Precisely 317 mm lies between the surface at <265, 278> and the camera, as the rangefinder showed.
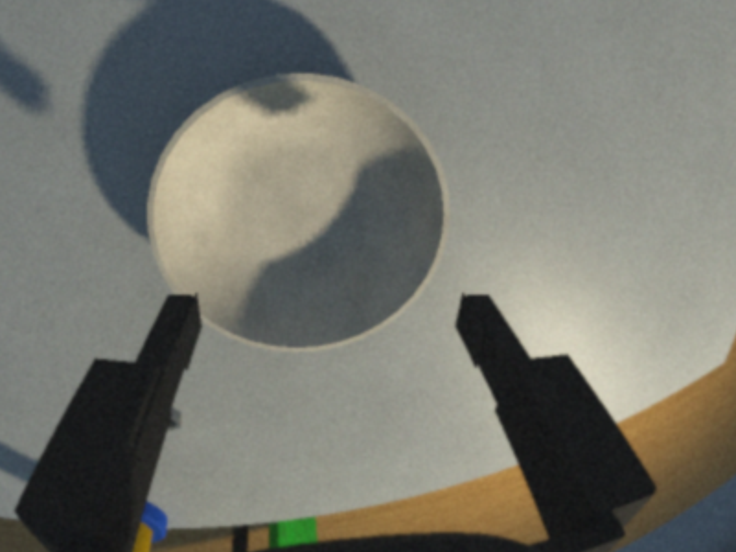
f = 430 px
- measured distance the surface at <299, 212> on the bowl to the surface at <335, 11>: 142 mm
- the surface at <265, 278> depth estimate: 317 mm
